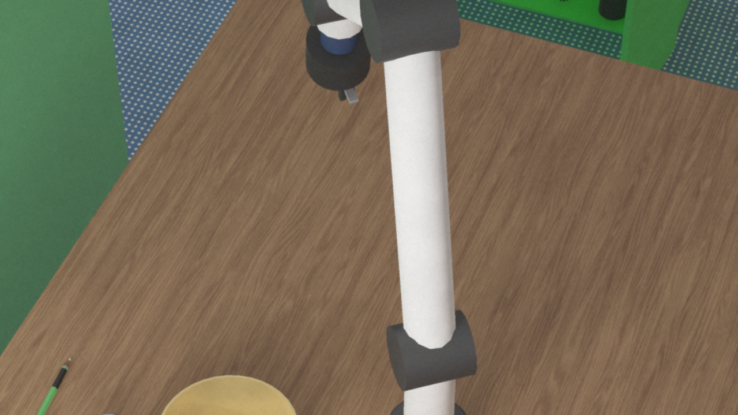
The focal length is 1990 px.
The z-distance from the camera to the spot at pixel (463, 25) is 301 cm.
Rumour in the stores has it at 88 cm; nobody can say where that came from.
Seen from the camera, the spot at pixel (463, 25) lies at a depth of 301 cm.
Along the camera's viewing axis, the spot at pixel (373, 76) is 293 cm out.
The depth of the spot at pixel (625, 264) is 268 cm.
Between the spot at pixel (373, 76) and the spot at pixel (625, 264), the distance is 50 cm.
